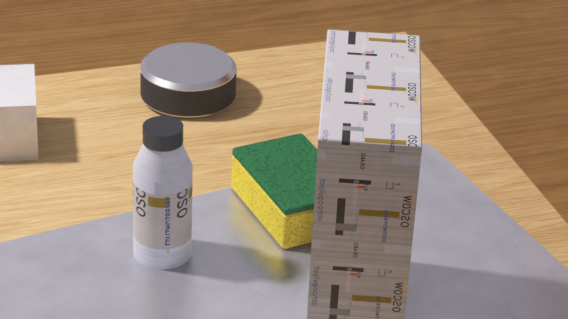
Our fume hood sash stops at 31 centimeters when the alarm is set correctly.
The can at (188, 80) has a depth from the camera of 143 centimeters.
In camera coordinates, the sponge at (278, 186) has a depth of 129 centimeters.
